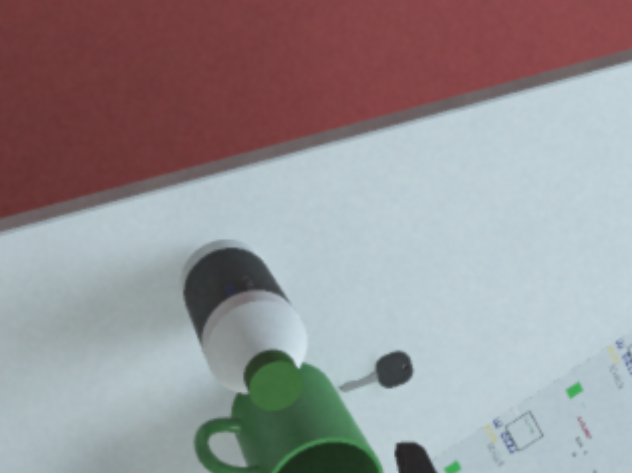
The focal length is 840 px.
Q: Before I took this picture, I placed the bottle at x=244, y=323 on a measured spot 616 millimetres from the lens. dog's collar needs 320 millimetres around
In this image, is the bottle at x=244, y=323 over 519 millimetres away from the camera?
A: Yes
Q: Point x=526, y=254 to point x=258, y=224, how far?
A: 267 millimetres
